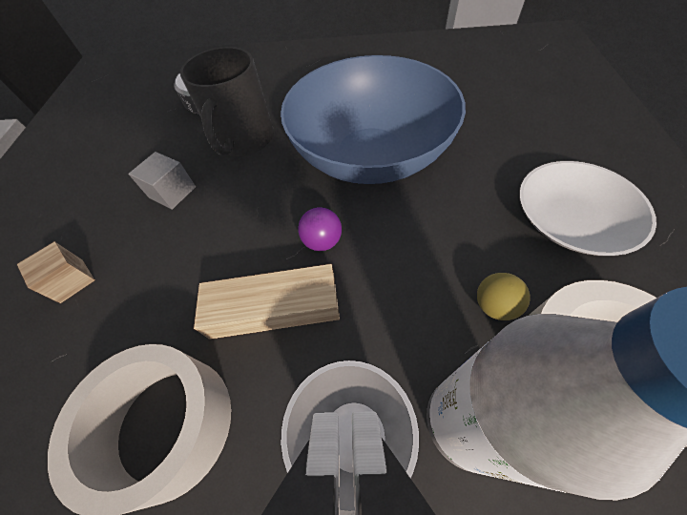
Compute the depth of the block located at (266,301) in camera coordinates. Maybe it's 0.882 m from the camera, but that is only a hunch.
0.265 m
